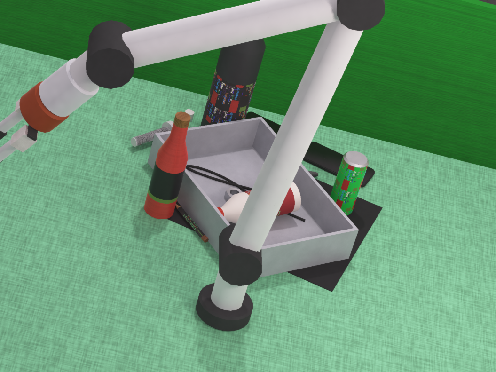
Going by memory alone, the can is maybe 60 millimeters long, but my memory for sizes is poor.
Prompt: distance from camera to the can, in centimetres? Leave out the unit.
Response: 361

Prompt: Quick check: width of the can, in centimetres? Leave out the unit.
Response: 5

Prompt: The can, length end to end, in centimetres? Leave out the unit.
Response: 12

